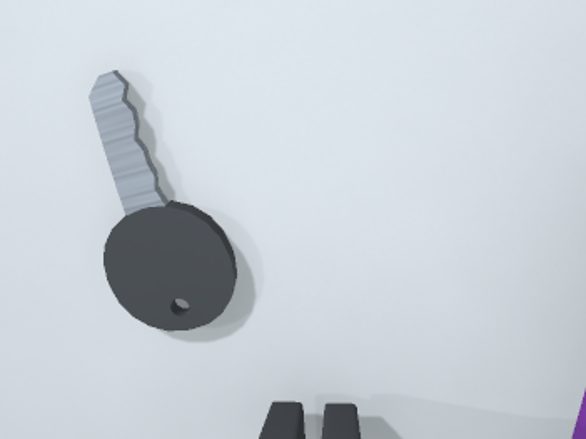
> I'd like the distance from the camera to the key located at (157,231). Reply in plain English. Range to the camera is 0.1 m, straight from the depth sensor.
It's 0.1 m, as stated.
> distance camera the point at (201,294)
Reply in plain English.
That's 0.104 m.
